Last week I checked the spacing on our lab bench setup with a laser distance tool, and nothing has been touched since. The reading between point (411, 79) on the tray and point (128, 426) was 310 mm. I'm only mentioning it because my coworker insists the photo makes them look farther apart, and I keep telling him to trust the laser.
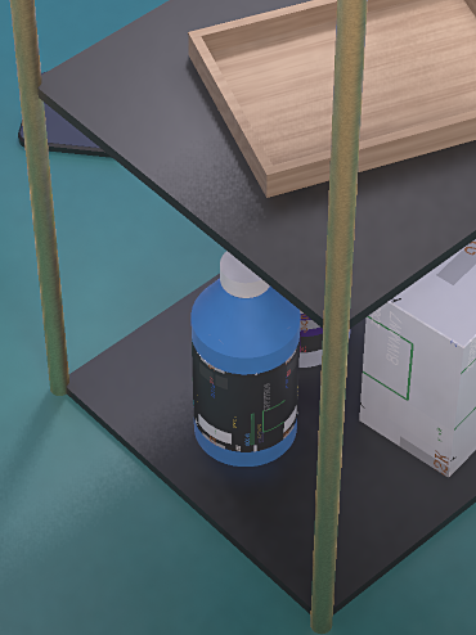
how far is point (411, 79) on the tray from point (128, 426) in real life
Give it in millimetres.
310 mm
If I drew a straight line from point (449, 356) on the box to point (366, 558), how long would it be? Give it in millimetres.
135 mm
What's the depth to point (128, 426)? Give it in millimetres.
1374 mm
